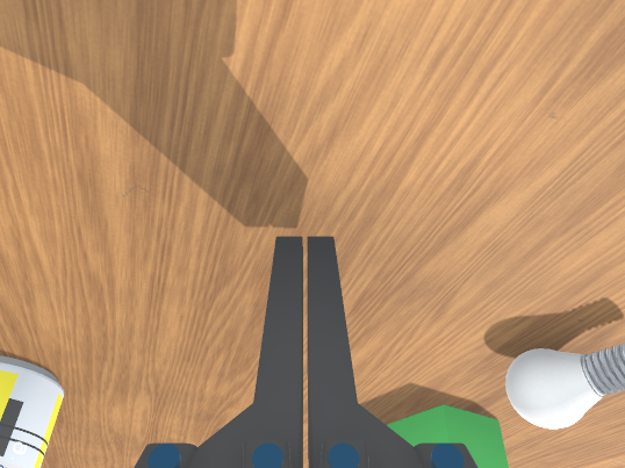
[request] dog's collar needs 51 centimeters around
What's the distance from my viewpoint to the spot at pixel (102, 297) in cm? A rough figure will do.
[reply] 16 centimeters
